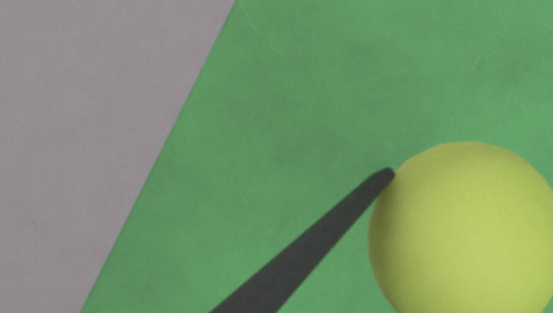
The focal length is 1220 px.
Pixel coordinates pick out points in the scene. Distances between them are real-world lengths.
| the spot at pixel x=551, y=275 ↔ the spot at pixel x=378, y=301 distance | 15.7 centimetres |
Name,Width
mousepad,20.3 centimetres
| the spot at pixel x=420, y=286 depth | 45.4 centimetres |
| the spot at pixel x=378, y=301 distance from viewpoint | 60.5 centimetres |
